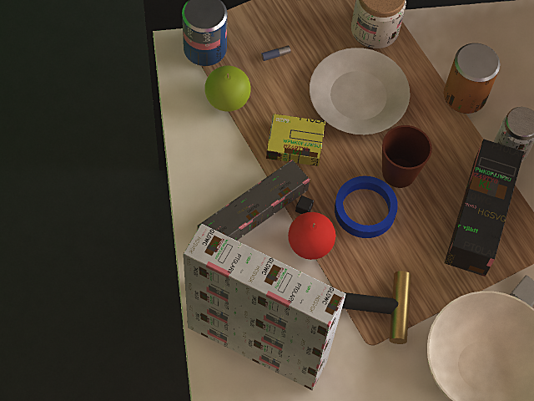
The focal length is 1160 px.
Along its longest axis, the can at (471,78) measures 12 centimetres.
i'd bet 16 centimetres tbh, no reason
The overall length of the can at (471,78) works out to 12 centimetres.
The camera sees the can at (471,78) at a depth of 186 centimetres.
